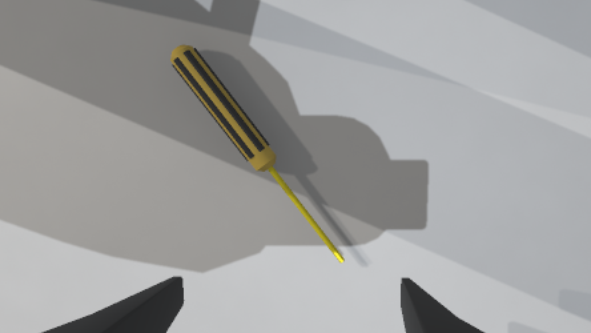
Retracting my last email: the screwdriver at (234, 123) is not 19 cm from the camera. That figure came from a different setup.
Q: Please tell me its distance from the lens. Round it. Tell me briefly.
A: Looks like 23 cm.
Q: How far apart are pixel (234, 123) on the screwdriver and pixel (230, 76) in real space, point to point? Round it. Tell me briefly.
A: Around 3 cm.
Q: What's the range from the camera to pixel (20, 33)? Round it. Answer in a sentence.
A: It's roughly 26 cm from the lens.
